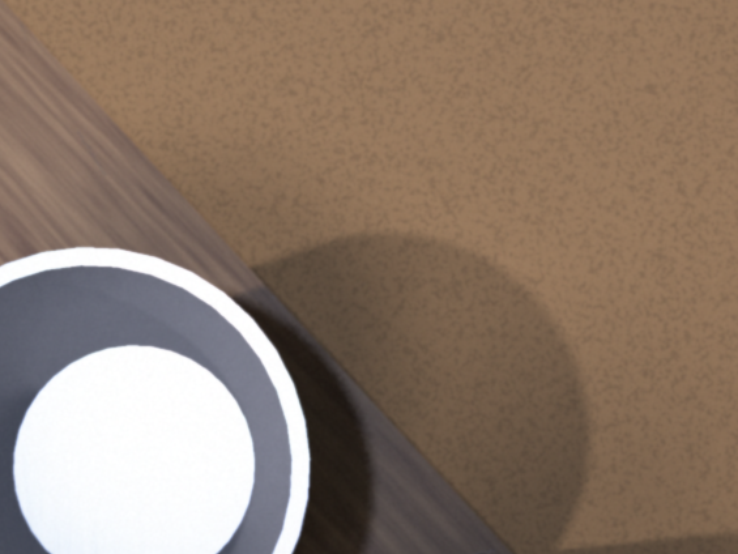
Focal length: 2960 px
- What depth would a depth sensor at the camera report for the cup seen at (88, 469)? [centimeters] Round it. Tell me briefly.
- Estimated at 66 centimeters.
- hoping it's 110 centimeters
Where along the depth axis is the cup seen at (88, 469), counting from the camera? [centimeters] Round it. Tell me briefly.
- Looks like 66 centimeters.
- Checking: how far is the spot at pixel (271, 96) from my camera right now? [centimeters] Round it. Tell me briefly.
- Looks like 64 centimeters.
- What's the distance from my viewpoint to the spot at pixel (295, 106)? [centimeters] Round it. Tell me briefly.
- About 64 centimeters from the camera.
